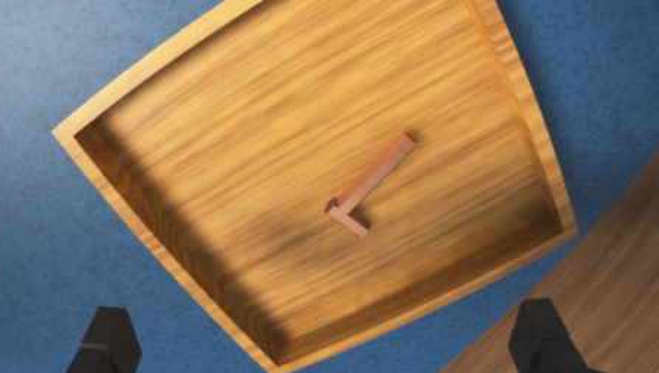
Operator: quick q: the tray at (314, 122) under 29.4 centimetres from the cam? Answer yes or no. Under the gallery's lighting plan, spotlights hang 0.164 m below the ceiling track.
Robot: Yes
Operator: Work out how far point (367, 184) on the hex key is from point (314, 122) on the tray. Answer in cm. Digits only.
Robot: 2.7
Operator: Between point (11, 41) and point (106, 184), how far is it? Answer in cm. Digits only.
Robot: 6.4
